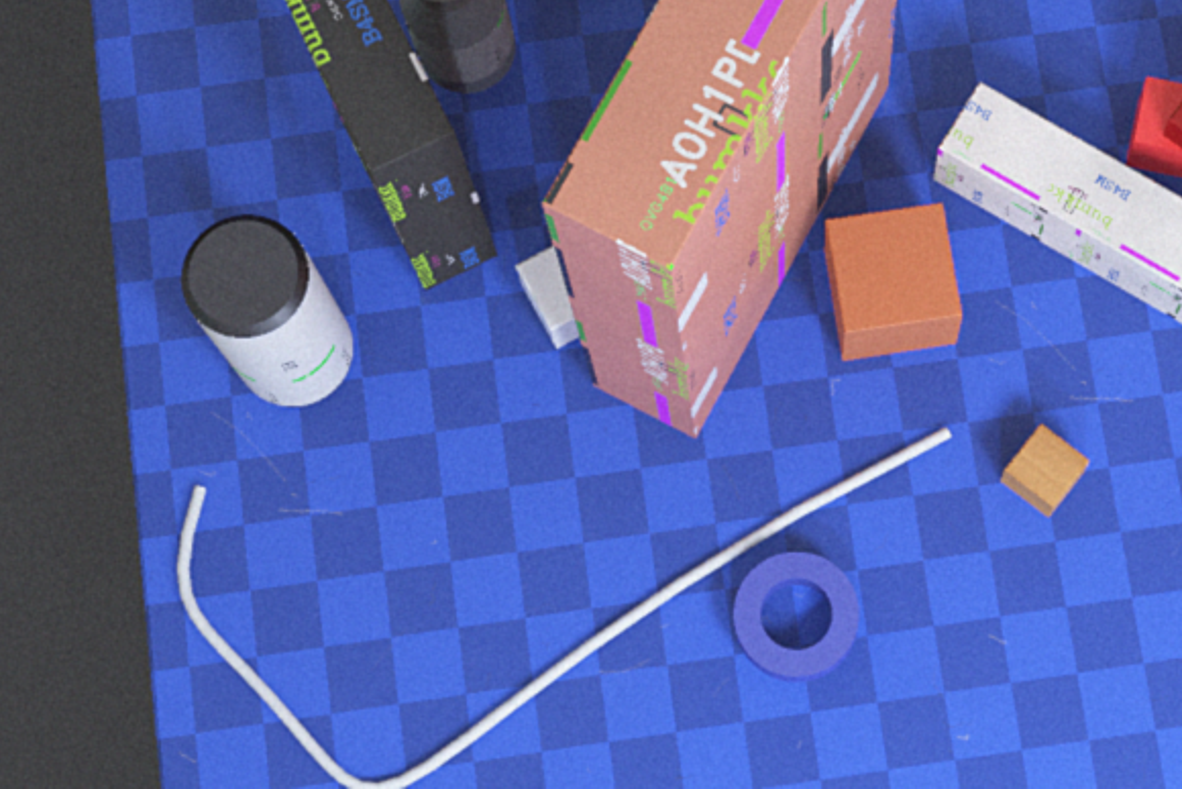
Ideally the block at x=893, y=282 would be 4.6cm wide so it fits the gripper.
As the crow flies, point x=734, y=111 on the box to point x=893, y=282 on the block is 24.3cm.
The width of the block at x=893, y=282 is 5.4cm.
